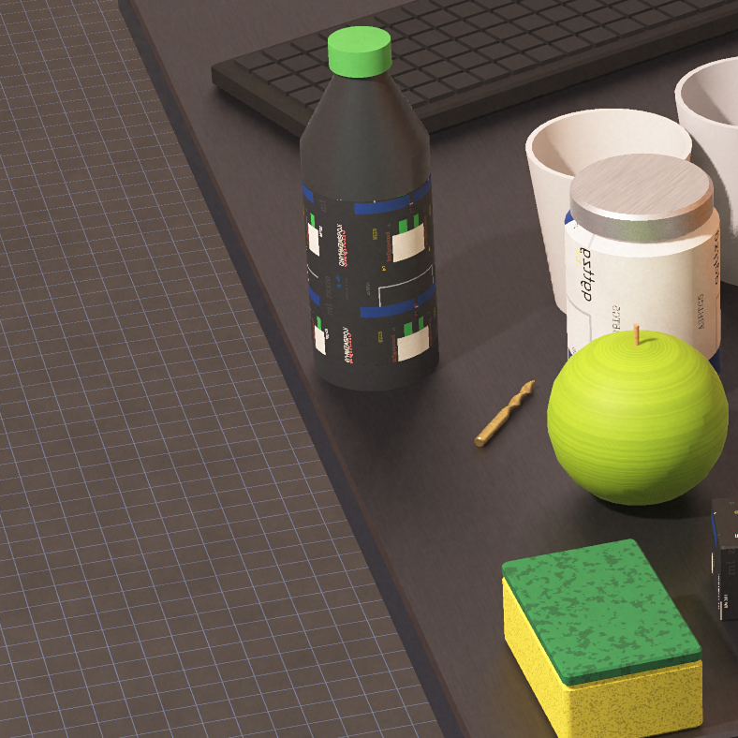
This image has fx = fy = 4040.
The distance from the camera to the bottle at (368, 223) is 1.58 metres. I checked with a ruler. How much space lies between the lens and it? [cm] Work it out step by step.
Distance from the camera = 158.0 cm (given)
No estimate is needed, so the answer is 158.0 cm.
